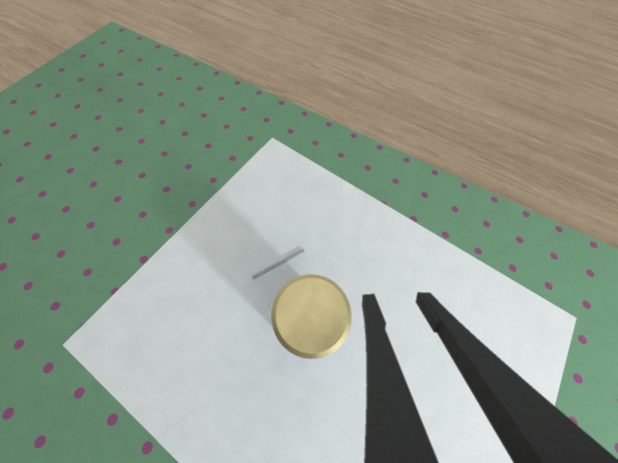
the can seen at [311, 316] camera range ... 0.199 metres.
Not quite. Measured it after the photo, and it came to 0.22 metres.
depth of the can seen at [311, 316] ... 0.22 metres.
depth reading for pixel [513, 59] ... 2.032 metres.
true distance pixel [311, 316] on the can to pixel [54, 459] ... 0.346 metres.
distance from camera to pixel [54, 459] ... 0.28 metres.
